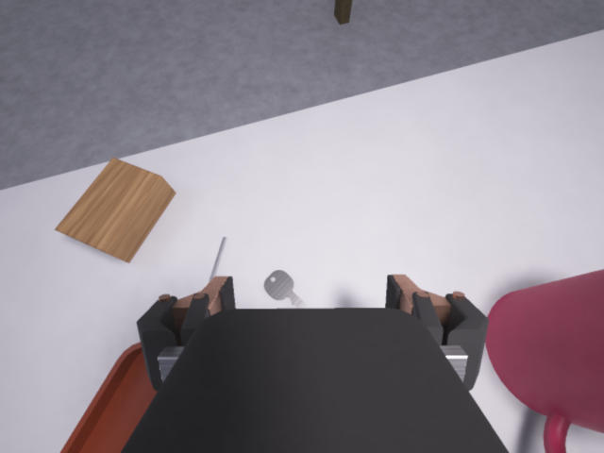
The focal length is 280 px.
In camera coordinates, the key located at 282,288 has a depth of 22.2 cm.
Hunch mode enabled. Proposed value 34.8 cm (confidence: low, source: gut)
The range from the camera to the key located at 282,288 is 22.2 cm.
